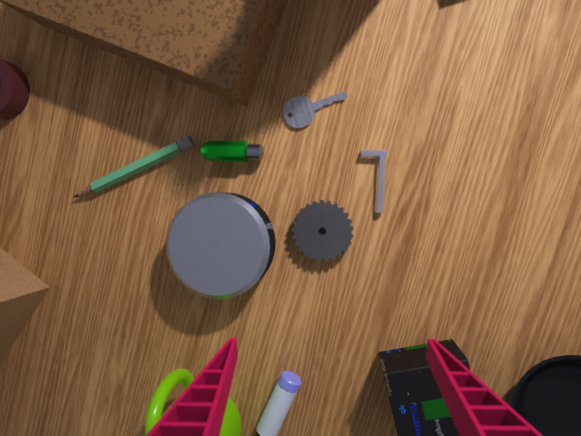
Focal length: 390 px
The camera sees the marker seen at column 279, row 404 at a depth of 32 centimetres.
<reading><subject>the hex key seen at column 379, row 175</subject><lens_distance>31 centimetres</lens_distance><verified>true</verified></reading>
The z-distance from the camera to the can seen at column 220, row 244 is 30 centimetres.
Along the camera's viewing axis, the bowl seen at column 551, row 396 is 30 centimetres out.
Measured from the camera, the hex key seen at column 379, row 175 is 31 centimetres away.
